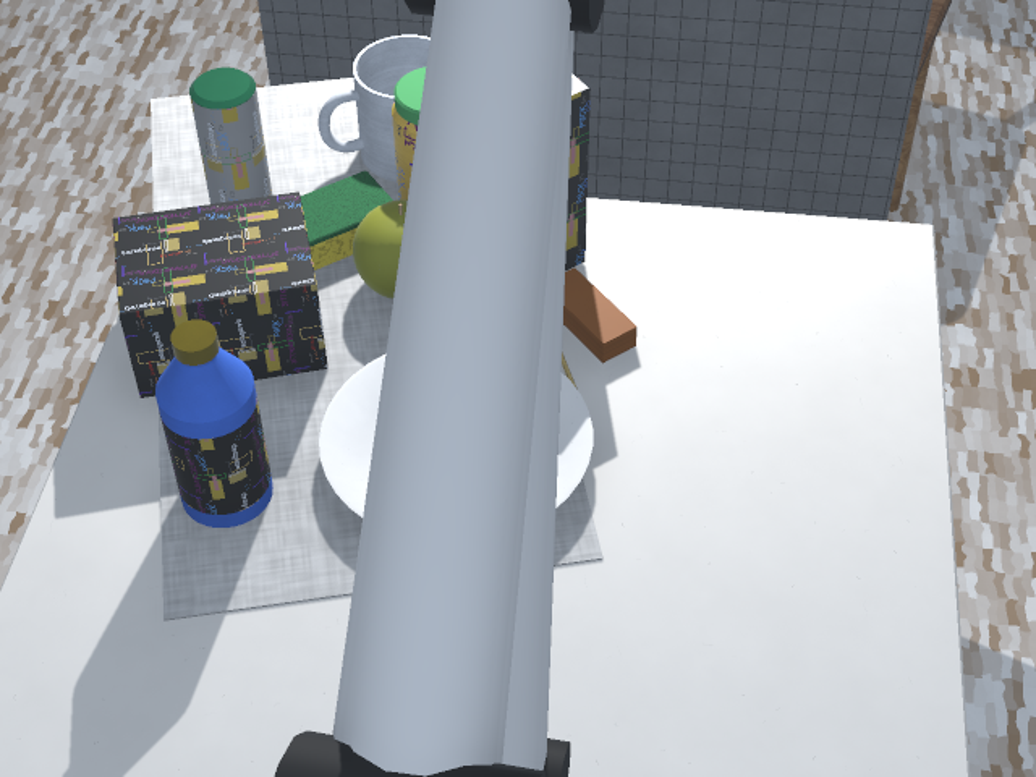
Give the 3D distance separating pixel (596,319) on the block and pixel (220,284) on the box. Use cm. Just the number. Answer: 29.1
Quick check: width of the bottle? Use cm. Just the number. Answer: 6.5
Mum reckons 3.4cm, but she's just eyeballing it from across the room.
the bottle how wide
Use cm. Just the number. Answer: 6.5
